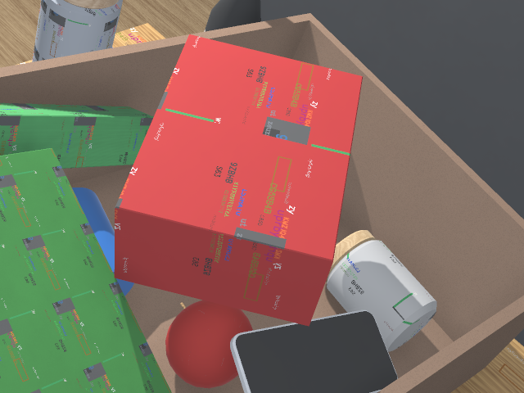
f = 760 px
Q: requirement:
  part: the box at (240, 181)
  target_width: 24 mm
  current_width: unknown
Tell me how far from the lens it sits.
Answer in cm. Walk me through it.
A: Real span ≈ 15.8 cm
Edges: (138, 152), (342, 202)
Span in the image = √((342 - 138)² + (202 - 152)²) = 210 px
Distance = focal length · real span / span in the image = 760 · 15.8 / 210 = 57.2 cm
